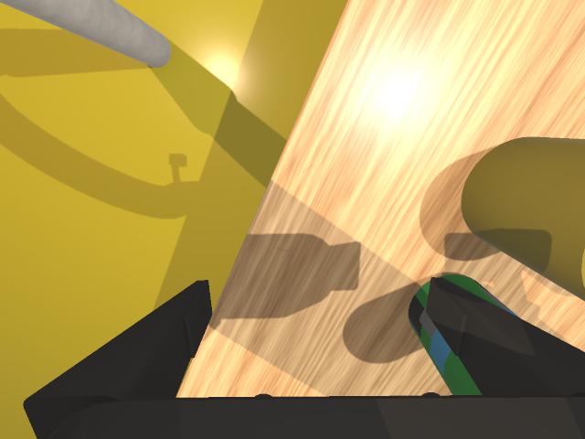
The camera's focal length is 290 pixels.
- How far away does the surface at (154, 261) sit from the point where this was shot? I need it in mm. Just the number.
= 1012
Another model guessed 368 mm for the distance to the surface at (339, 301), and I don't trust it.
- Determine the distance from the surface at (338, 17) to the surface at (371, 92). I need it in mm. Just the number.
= 795
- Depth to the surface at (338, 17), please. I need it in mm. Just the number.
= 789
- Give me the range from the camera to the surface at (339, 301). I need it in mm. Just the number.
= 200
